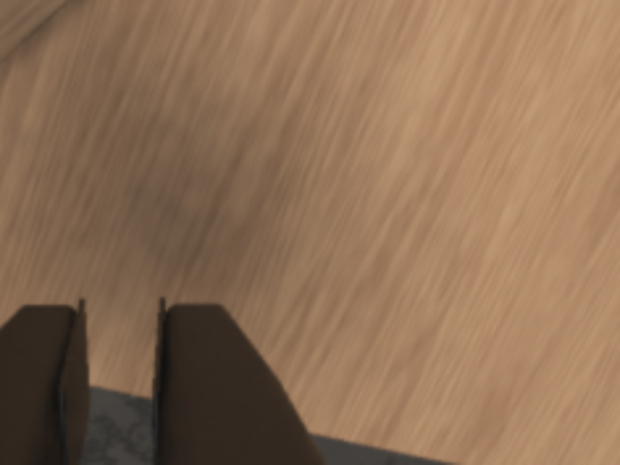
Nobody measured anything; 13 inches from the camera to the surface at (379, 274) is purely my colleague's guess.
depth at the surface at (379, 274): 17 inches
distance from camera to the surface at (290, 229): 17 inches
